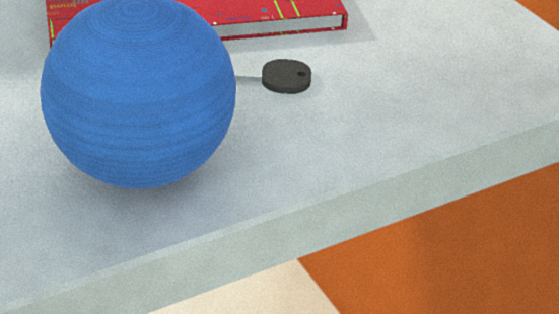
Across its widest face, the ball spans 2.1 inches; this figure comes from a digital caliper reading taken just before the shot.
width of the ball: 2.1 inches
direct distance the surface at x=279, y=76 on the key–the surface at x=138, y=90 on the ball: 3.5 inches
